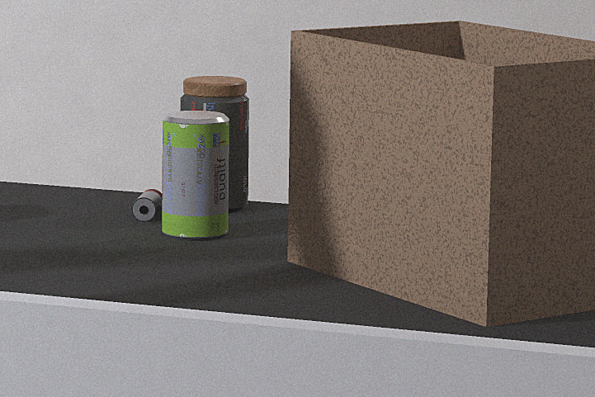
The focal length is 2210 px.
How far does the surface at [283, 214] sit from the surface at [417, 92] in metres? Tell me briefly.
~0.45 meters
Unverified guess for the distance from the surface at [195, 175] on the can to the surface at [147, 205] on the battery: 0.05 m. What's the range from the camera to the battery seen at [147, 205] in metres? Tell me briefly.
That's 2.28 meters.
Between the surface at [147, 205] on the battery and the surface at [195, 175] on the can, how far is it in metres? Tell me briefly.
Estimated: 0.12 meters.
